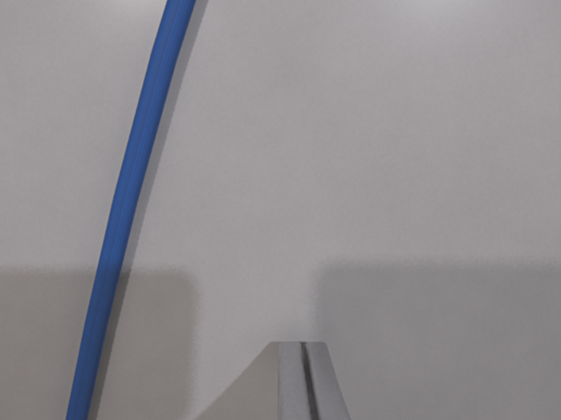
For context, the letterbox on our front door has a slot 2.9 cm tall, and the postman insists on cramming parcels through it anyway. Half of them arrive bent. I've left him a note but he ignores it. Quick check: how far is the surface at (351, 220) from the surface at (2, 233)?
8.9 cm

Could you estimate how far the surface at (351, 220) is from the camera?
9.3 cm

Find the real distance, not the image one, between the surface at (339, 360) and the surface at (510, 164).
6.8 cm

